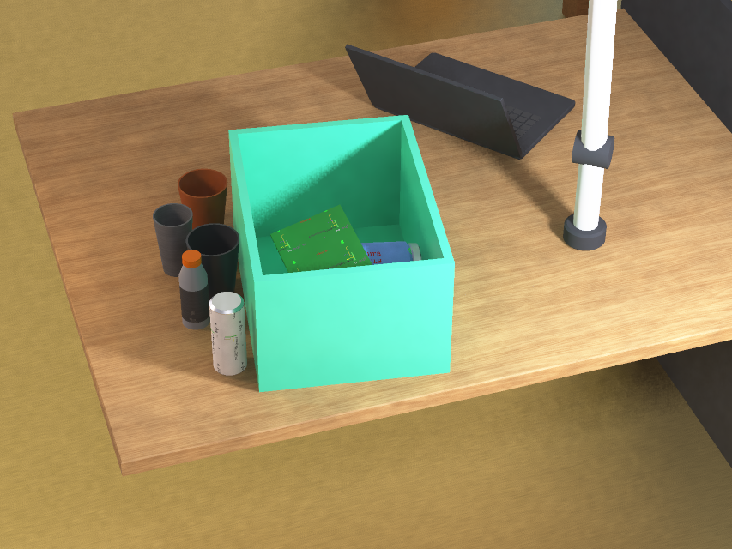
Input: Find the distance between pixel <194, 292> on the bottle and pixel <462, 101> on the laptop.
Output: Somewhere around 0.64m.
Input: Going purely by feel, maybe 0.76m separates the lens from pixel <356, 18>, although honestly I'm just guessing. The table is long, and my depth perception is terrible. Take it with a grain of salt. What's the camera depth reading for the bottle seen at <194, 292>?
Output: Looks like 2.79m.
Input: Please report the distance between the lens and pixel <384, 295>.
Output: Roughly 2.64m.
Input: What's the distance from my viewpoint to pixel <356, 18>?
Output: Close to 4.93m.
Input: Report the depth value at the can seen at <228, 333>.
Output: The depth is 2.69m.
